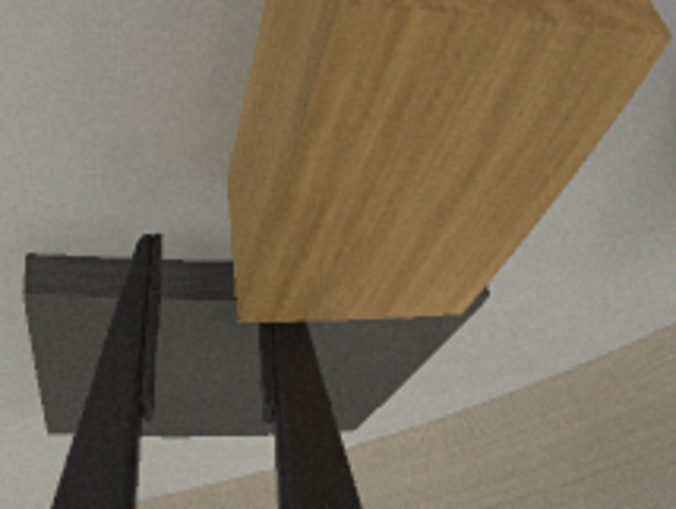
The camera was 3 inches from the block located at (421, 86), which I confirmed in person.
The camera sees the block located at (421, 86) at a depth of 3 inches.
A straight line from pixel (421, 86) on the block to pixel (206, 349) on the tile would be 5 inches long.
